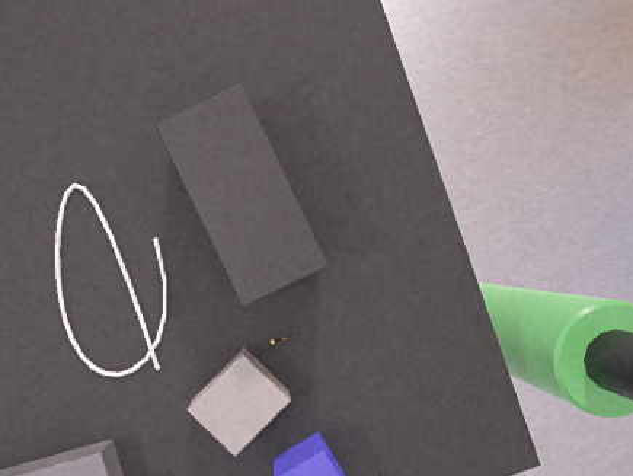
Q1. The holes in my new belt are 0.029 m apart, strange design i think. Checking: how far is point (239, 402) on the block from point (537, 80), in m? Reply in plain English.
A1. Looks like 1.268 m.

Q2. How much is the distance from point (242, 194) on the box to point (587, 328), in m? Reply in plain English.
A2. 0.277 m

